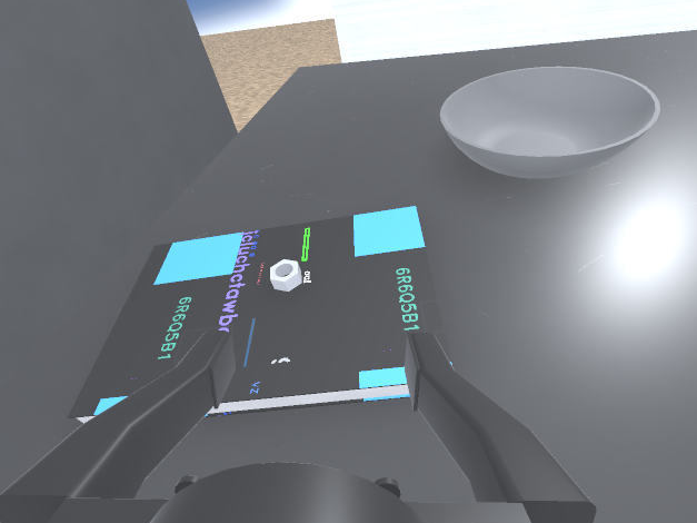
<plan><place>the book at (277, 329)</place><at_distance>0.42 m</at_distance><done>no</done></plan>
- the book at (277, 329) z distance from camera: 0.245 m
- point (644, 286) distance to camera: 0.239 m
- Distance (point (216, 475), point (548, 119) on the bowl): 0.412 m
